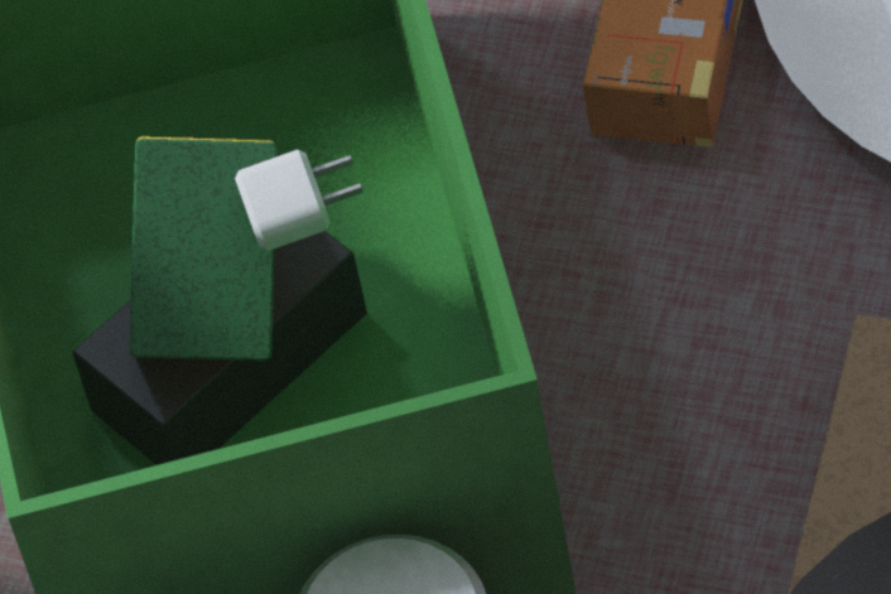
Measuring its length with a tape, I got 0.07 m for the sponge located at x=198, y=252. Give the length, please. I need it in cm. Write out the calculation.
Actual size: about 7.0 cm (from the question)
So the length is 7.0 cm.
